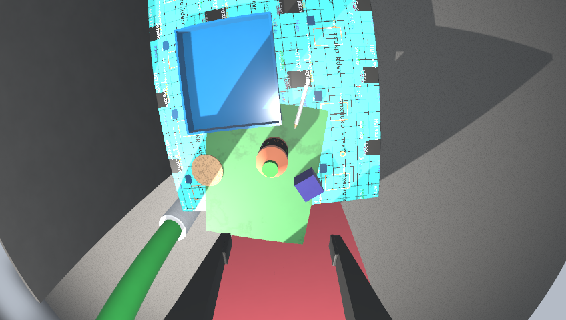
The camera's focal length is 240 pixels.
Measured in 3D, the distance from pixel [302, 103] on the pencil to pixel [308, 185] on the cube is 19 cm.
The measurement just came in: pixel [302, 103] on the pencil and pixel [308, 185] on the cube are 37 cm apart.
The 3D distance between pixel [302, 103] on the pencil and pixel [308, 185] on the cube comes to 37 cm.
